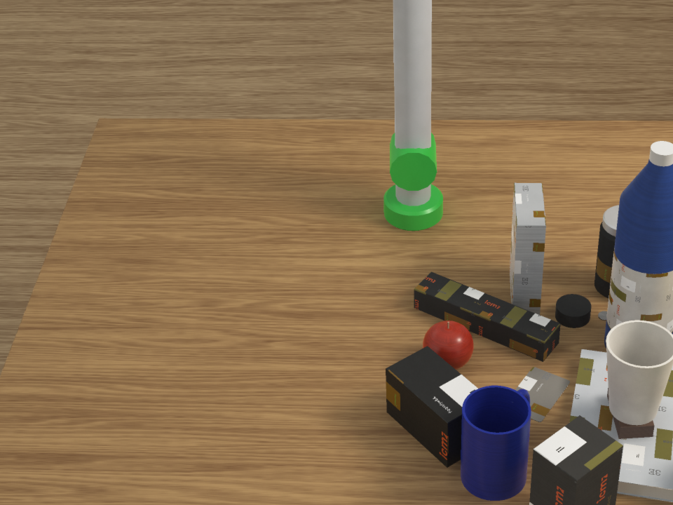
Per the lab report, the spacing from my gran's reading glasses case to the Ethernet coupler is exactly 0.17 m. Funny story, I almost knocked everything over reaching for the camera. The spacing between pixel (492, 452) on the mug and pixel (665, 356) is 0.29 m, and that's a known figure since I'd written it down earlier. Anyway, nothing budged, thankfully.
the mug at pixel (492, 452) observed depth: 1.78 m
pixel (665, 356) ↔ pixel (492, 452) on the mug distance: 0.29 m
